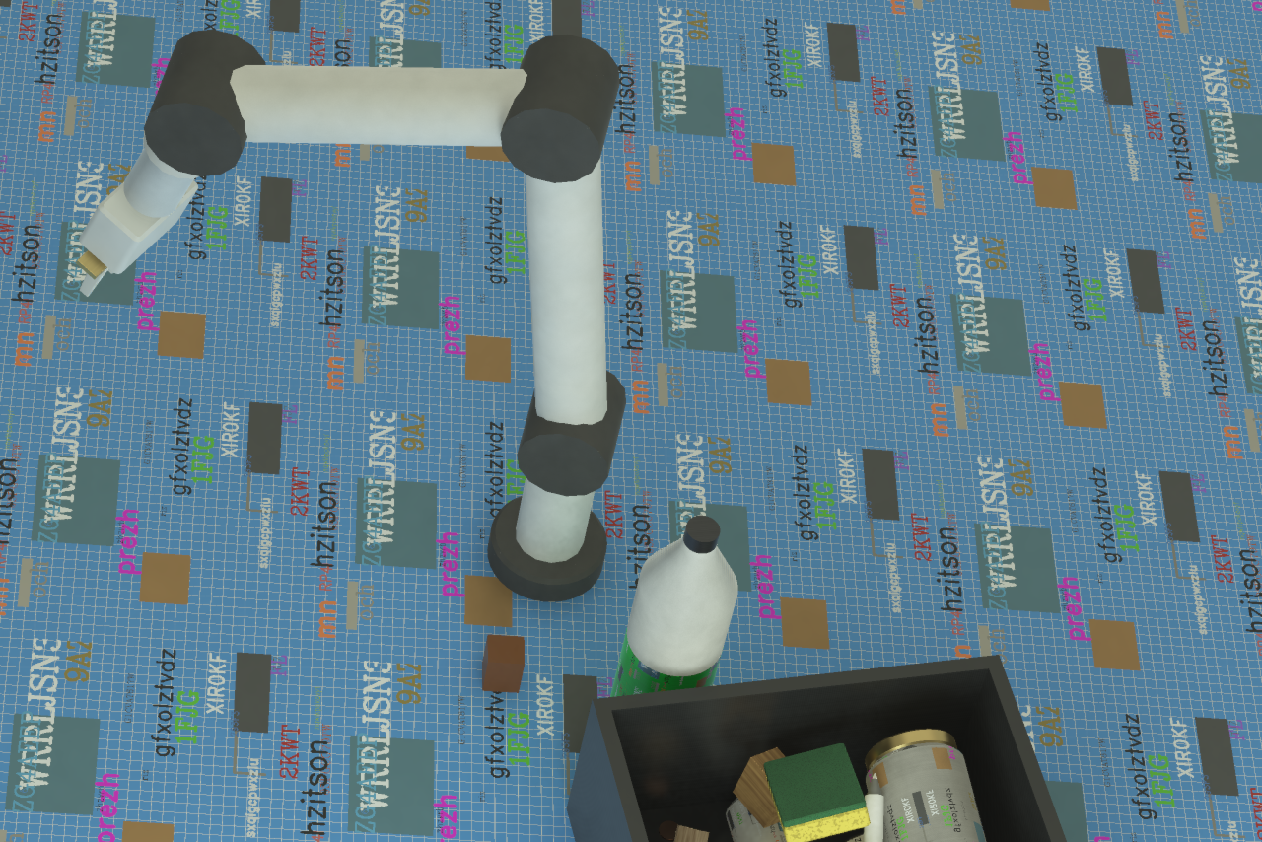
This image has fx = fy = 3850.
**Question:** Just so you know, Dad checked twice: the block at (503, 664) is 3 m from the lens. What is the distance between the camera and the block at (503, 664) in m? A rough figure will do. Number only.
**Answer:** 3

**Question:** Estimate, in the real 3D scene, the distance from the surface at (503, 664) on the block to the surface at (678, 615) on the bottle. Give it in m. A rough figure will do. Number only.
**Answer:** 0.2

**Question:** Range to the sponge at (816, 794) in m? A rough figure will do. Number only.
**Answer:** 2.8

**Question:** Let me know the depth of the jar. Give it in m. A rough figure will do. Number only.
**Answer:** 2.8

